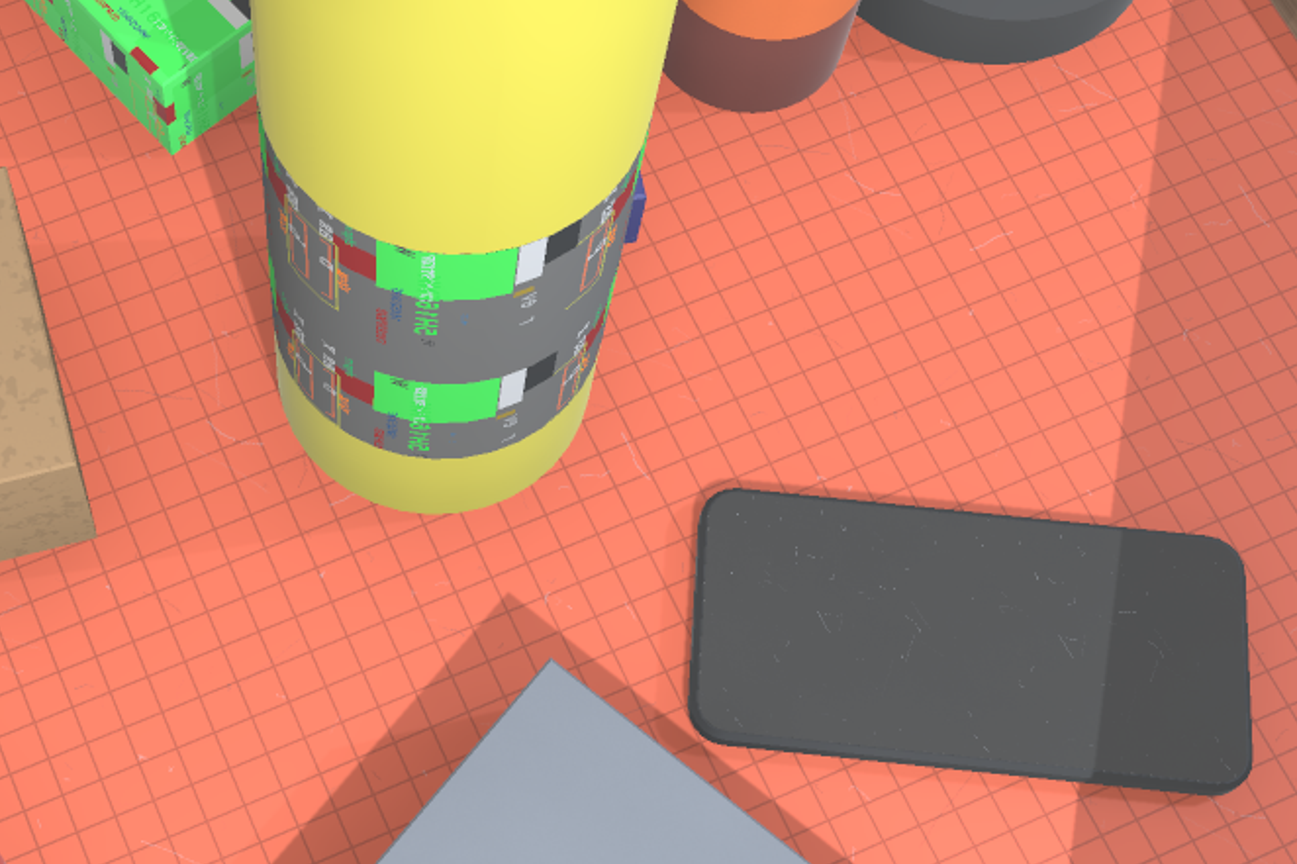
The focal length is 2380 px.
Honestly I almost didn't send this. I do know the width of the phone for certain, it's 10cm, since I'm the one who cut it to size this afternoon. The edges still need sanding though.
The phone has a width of 10cm.
